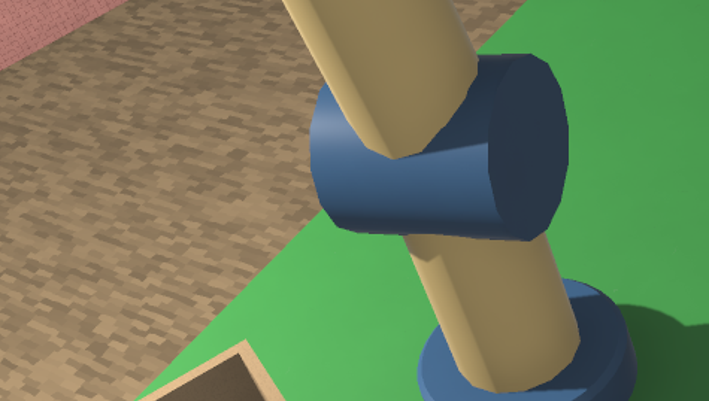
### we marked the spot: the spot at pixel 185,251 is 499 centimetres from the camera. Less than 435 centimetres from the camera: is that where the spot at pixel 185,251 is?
no

